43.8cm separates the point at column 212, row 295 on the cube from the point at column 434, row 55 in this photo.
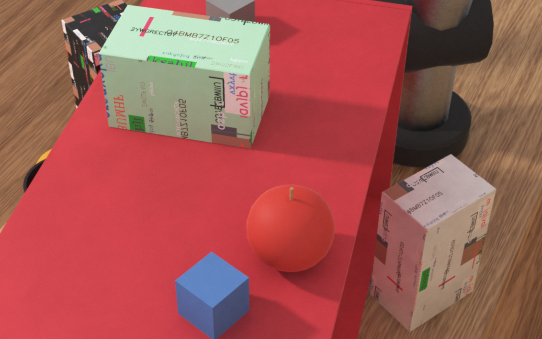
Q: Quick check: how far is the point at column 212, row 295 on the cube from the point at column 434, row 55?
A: 43.8cm
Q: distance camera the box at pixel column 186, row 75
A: 62.4cm
